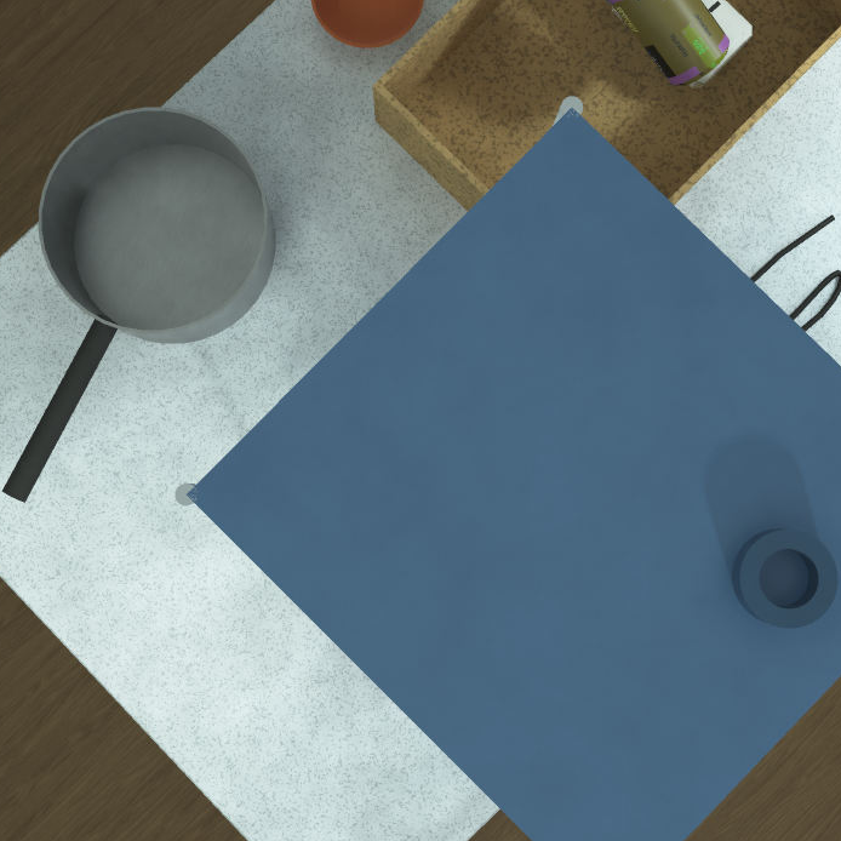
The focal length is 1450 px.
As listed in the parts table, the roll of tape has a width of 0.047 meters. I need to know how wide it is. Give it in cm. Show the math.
Physical span = 4.7 cm (from the question)
No estimate is needed, so the answer is 4.7 cm.
